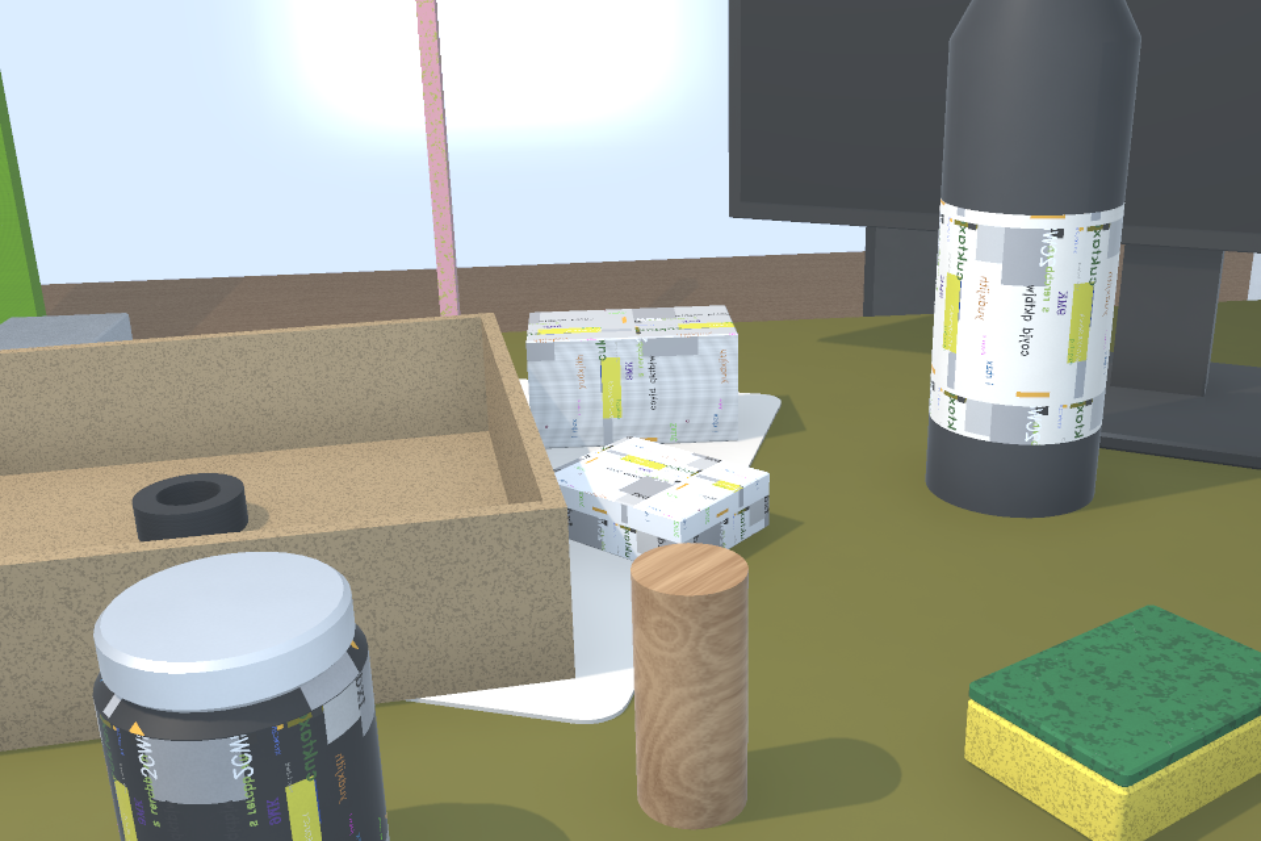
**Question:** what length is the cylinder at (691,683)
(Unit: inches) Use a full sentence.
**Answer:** The overall length of the cylinder at (691,683) works out to 3.7in.

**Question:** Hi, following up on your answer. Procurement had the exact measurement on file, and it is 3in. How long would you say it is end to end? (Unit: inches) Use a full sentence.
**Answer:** Along its longest axis, the cylinder at (691,683) measures 3in.

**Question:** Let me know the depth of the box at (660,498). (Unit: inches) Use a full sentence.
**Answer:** Seen from the camera, the box at (660,498) lies at a depth of 19.3in.

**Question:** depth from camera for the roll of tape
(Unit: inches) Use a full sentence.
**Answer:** Measured from the camera, the roll of tape is 19.9in away.

